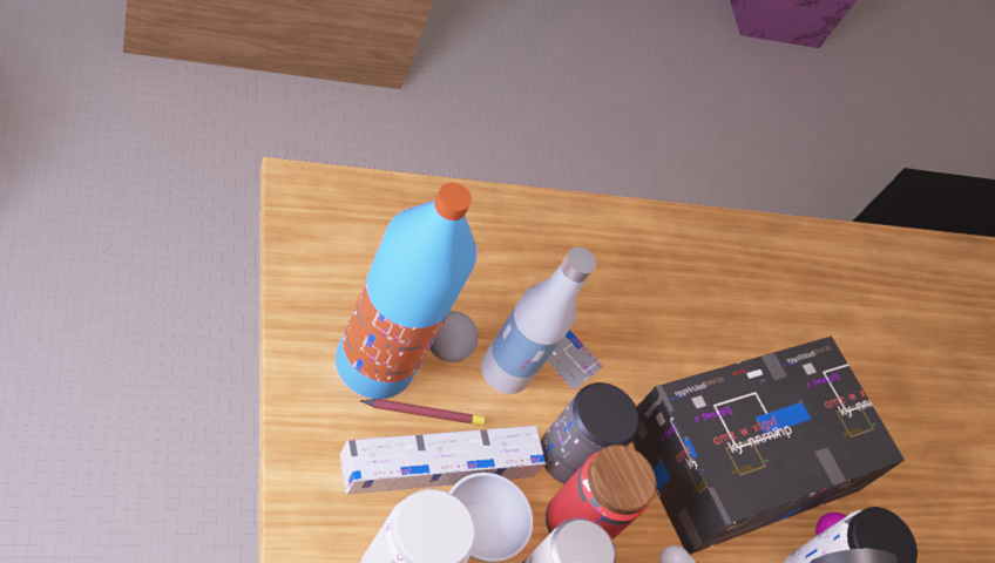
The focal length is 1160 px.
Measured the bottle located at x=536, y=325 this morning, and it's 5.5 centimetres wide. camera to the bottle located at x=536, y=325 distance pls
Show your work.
Real size = 5.5 cm, as given
Opposite edges: (518, 304), (564, 334)
Size in the image = √((564 − 518)² + (334 − 304)²) = 55 px
Distance = focal length × real size ÷ size in the image = 1160 × 5.5 ÷ 55 = 116.0 cm
